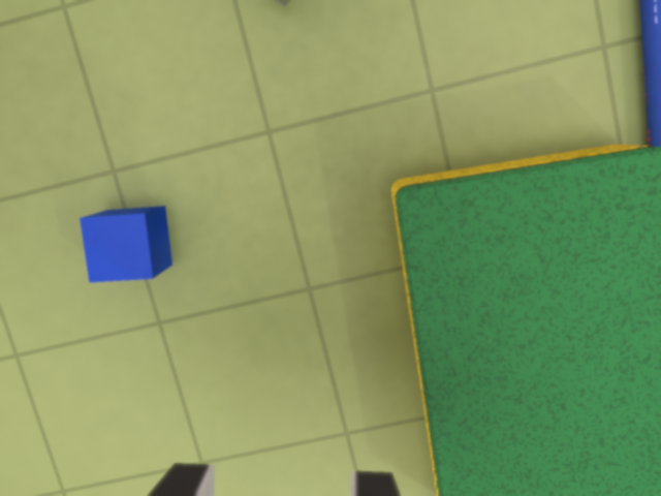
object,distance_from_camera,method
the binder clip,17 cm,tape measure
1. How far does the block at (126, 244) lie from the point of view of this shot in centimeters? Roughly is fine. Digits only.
16
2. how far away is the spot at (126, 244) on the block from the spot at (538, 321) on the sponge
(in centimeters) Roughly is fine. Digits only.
10
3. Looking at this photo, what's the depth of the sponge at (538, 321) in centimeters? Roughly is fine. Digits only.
15
